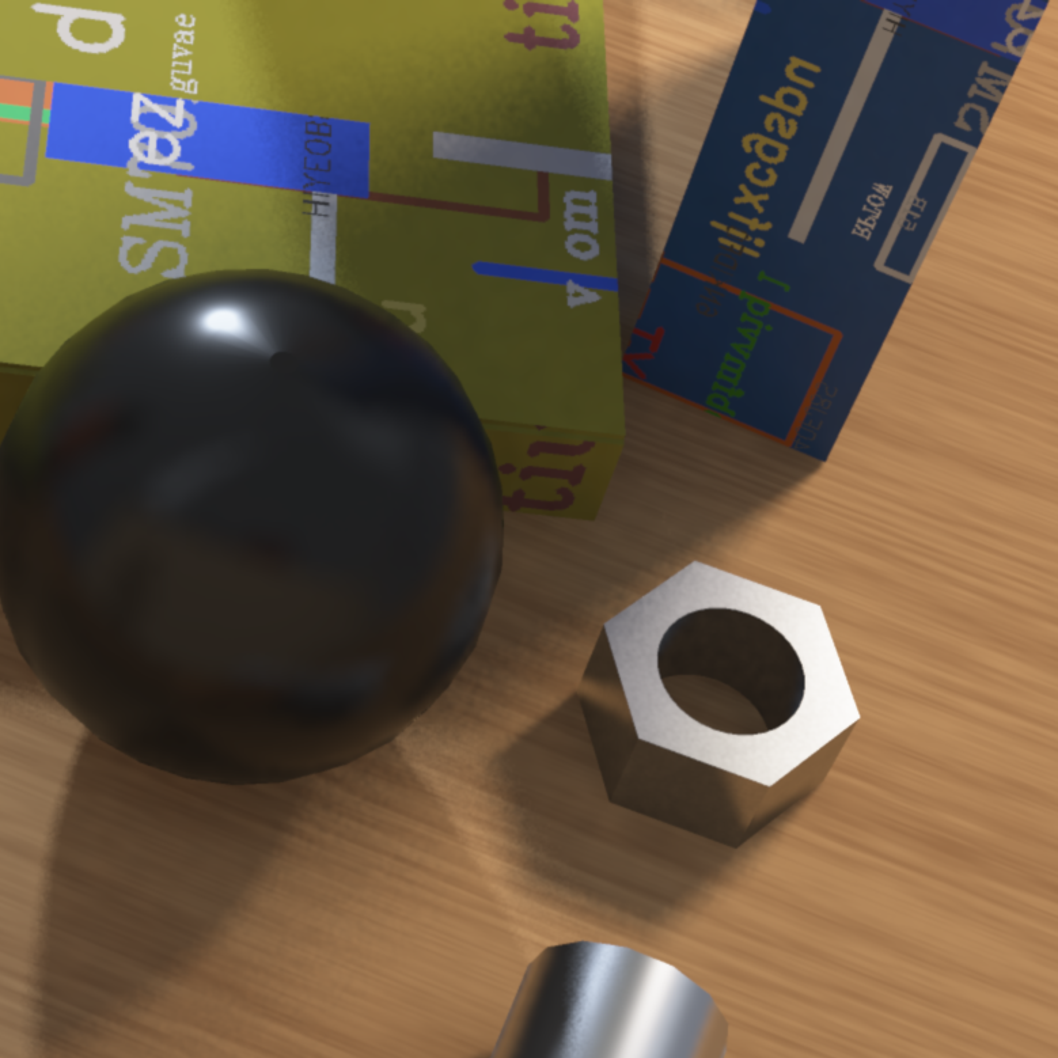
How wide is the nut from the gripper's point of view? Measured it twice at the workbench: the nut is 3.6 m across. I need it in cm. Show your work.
3.6 m can't be right, so I'll go by the picture.
Distance from the camera: about 38.8 cm
Edge pixels: (590, 658), (839, 750)
Size in the image = sqrt((839 - 590)^2 + (750 - 658)^2) = 265 px
Focal length: about 2830 px
Physical size = distance from the camera * size in the image / focal length = 38.8 * 265 / 2830 = 3.6 cm
